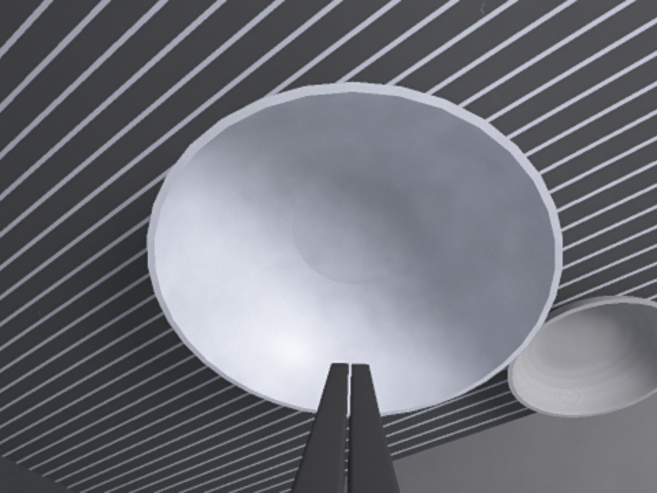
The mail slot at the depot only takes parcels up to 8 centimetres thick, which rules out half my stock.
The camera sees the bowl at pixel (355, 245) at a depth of 22.2 centimetres.
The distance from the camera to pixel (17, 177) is 22.1 centimetres.
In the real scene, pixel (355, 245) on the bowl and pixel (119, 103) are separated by 13.6 centimetres, point to point.
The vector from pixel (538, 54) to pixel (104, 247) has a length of 25.1 centimetres.
